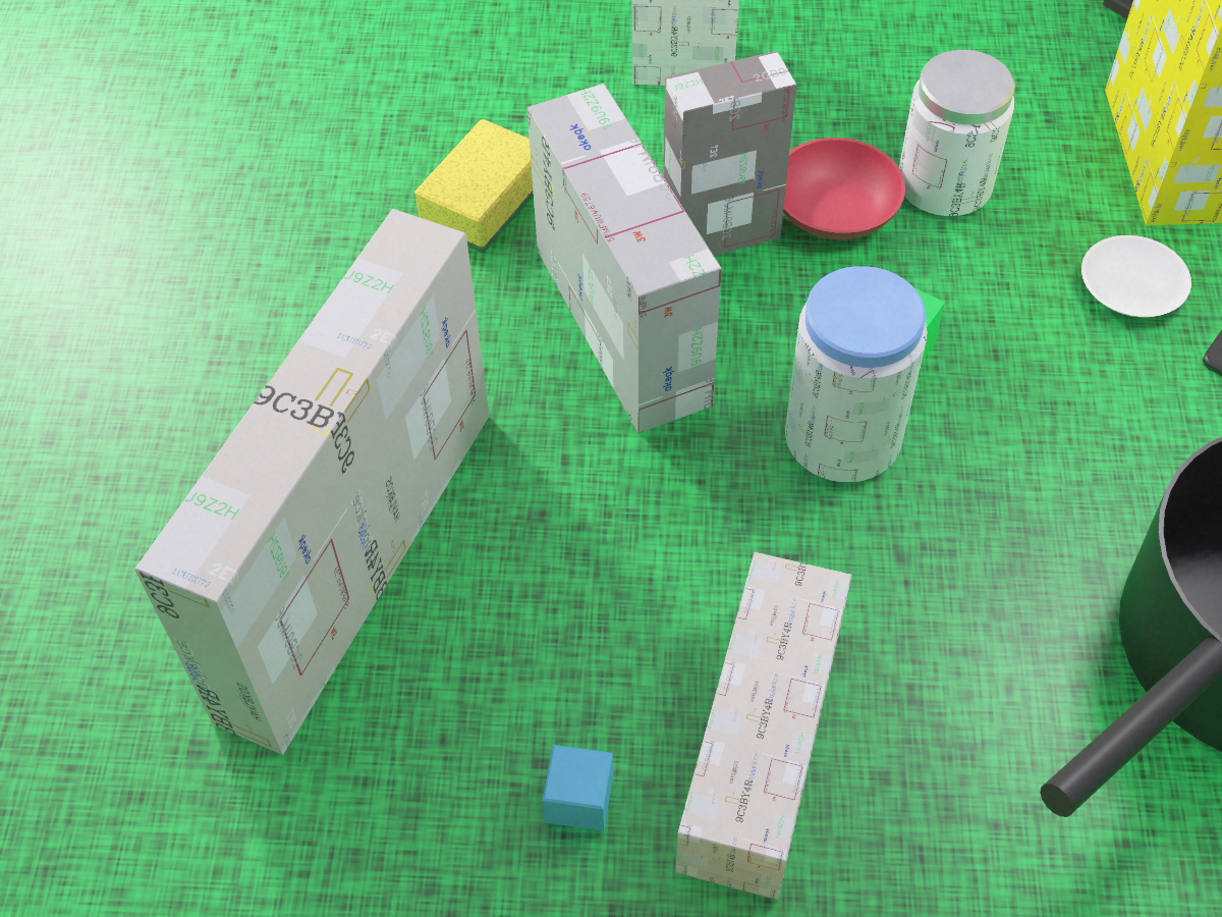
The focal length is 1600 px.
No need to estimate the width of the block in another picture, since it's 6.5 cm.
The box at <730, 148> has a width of 10 cm.
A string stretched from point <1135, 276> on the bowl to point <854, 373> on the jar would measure 35 cm.
